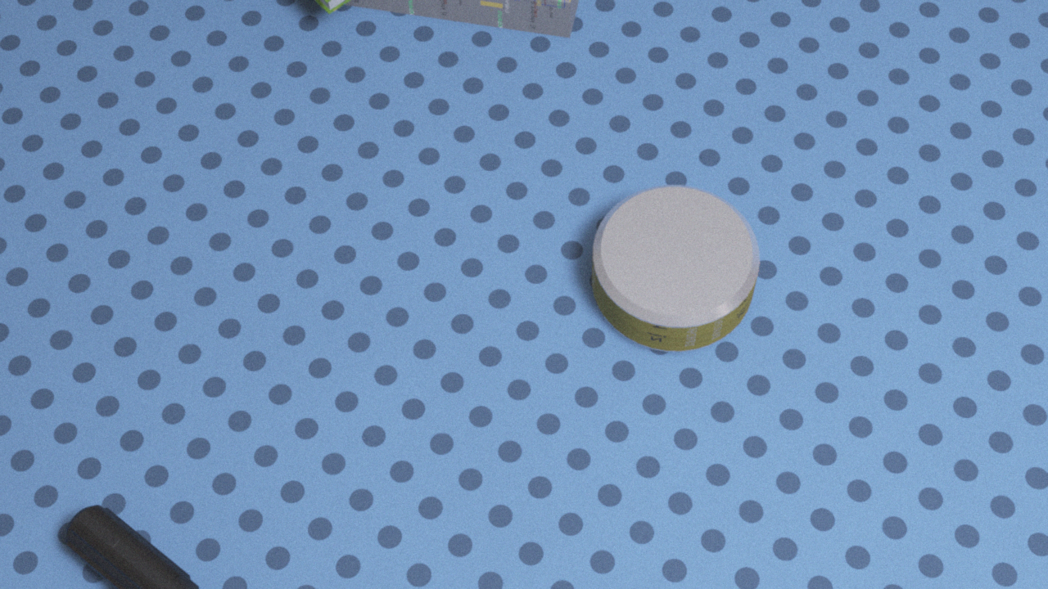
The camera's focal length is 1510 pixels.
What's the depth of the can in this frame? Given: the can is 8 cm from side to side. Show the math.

Real span ≈ 8.0 cm (from the question)
Endpoints: (592, 268), (758, 268)
Span in pixels = 758 − 592 = 166 px
Depth = focal length × real span ÷ span in pixels = 1510 × 8.0 ÷ 166 = 72.8 cm
